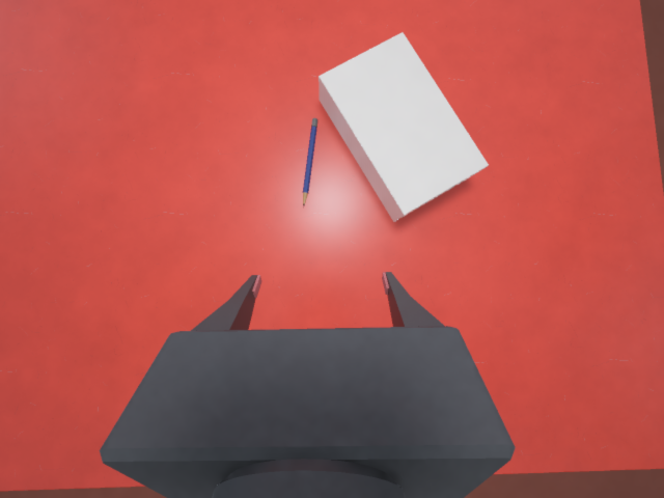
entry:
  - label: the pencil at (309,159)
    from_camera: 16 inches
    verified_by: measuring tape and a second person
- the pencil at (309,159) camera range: 16 inches
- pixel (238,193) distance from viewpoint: 16 inches
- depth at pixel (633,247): 17 inches
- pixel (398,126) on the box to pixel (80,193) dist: 20 inches
